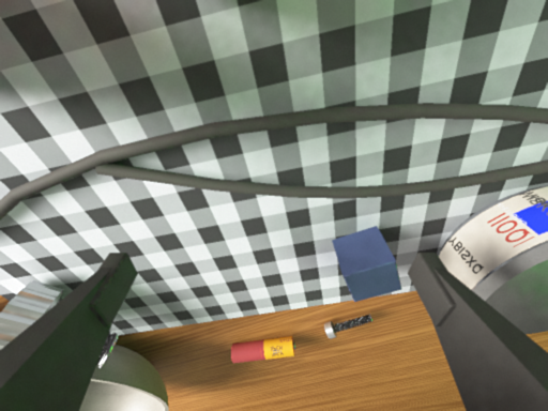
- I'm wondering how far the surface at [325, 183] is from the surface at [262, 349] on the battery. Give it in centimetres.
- It's about 15.1 cm.
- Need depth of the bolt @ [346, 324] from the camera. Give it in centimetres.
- It's roughly 18.6 cm from the lens.
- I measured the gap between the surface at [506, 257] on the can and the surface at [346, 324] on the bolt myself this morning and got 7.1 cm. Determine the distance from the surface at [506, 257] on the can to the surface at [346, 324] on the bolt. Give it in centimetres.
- Using the given value, 7.1 cm.
